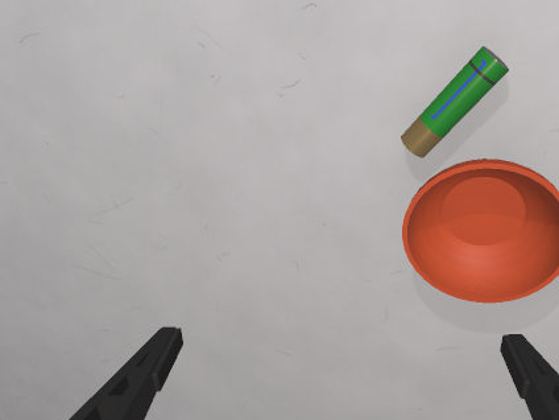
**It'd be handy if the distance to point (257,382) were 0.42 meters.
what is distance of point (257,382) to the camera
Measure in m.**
0.43 meters

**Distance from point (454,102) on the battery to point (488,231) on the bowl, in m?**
0.09 meters

